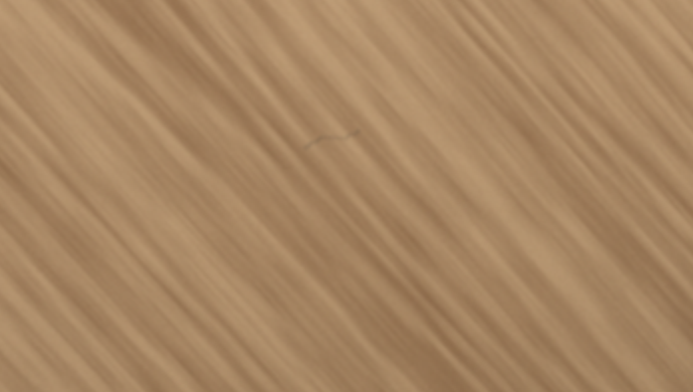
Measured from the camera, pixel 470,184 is 14.8 centimeters away.
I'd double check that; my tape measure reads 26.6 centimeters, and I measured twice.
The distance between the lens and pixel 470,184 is 26.6 centimeters.
